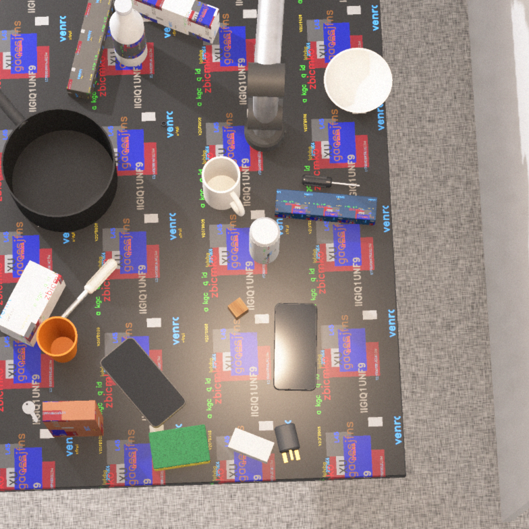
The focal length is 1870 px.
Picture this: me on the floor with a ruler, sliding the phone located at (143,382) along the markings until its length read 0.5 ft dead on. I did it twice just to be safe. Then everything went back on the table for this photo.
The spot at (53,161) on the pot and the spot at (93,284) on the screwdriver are 0.8 ft apart.
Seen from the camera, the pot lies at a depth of 10.7 ft.
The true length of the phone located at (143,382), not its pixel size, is 0.5 ft.
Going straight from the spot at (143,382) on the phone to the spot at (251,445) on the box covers 0.7 ft.
